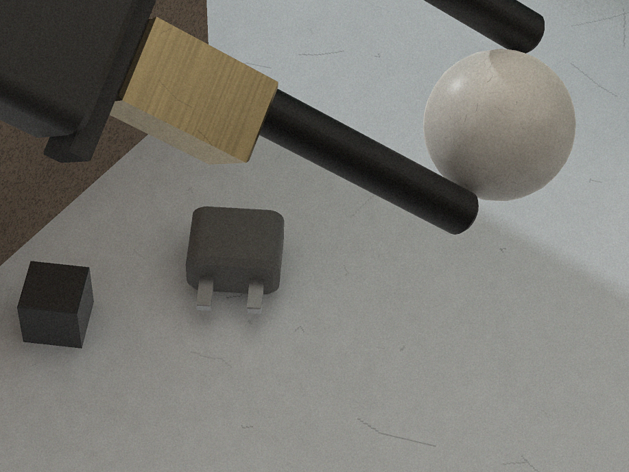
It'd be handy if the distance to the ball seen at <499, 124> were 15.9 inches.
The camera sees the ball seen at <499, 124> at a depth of 19.2 inches.
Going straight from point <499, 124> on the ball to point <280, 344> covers 12.4 inches.
